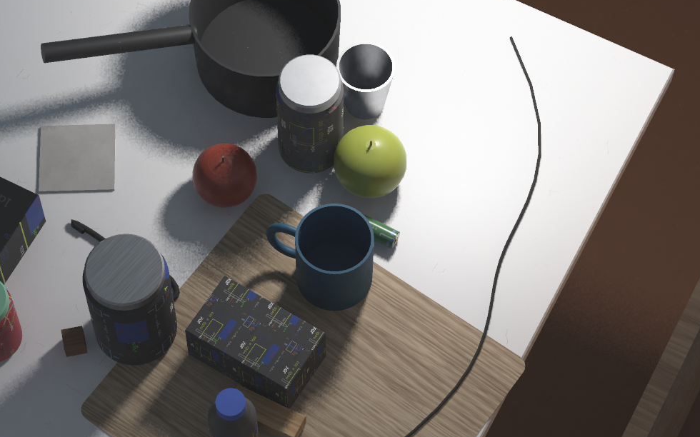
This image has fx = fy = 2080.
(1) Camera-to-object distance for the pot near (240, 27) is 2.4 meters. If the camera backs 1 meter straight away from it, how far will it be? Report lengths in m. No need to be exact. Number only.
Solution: 3.4
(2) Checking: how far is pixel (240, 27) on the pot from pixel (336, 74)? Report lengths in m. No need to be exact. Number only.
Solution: 0.2
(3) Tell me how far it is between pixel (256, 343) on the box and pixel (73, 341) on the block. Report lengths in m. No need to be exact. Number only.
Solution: 0.2
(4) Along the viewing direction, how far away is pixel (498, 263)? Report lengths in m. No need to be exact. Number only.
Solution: 2.3
